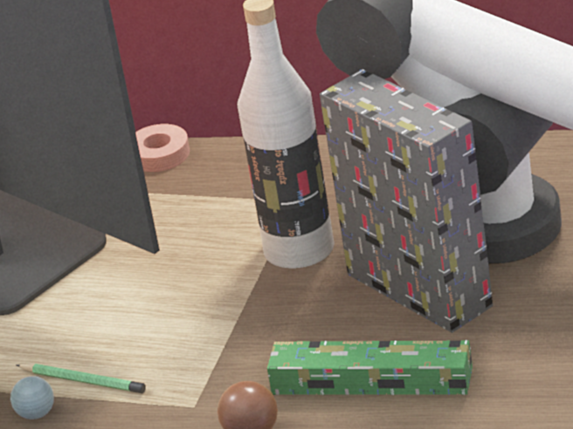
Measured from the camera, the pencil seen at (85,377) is 8.5 ft away.
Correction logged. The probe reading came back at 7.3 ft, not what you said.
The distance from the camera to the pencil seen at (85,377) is 7.3 ft.
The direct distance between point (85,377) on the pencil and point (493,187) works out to 1.3 ft.
